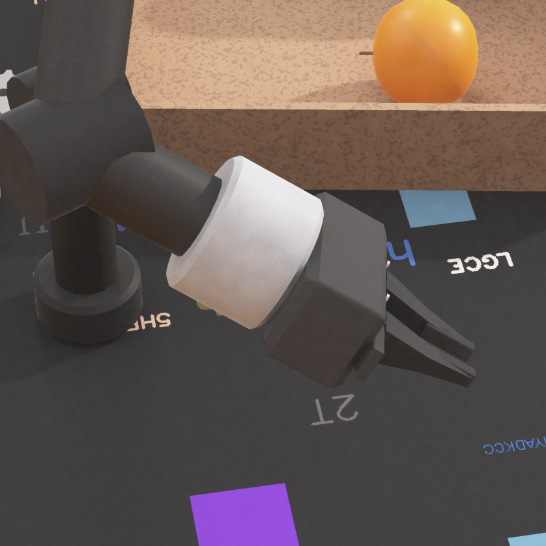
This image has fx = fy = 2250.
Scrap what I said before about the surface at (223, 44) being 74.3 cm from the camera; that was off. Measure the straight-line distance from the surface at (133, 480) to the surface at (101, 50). Approximately 44 cm.
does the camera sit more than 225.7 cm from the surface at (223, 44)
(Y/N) N
